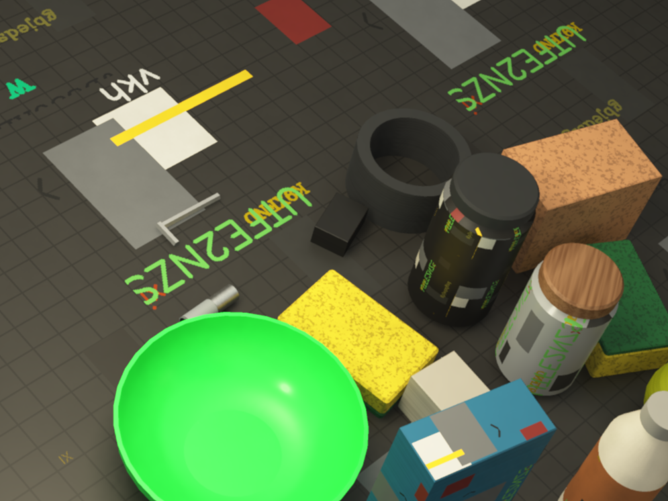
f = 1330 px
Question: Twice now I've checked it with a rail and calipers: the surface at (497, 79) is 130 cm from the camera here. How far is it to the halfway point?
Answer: 65 cm

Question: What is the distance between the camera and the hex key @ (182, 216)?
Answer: about 111 cm

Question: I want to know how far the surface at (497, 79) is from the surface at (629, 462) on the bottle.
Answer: about 50 cm

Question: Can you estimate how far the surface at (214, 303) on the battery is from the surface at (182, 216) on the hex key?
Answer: about 10 cm

